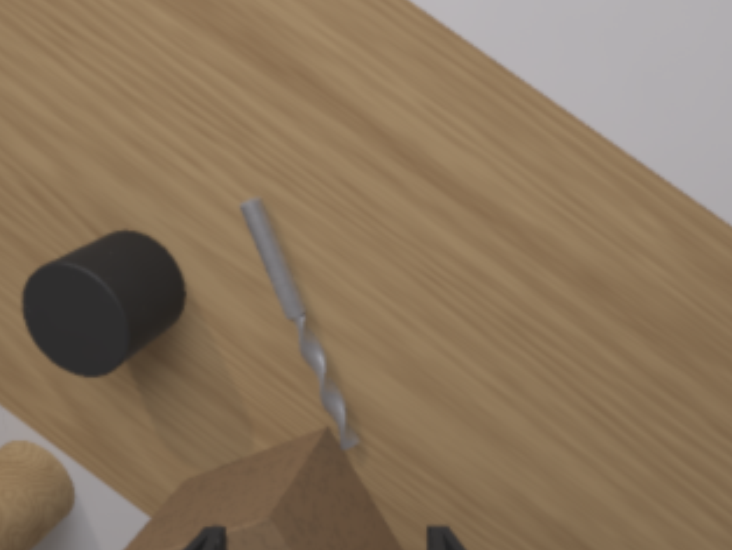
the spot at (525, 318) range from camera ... 0.24 m.
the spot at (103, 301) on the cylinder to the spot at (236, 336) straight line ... 0.05 m.
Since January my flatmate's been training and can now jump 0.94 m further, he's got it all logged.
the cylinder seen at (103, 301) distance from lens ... 0.24 m.
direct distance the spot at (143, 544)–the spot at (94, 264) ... 0.1 m.
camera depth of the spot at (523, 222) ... 0.23 m.
